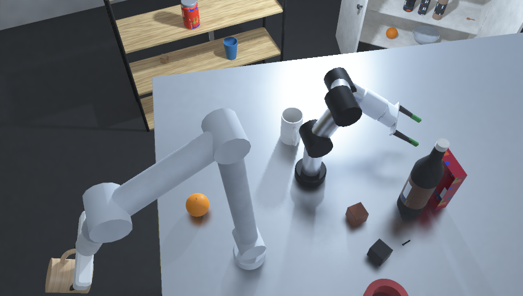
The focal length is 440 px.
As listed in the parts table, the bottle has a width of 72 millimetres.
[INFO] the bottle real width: 72 millimetres
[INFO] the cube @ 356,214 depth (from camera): 1249 millimetres
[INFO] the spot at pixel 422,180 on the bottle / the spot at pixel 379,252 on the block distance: 223 millimetres
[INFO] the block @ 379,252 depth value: 1178 millimetres
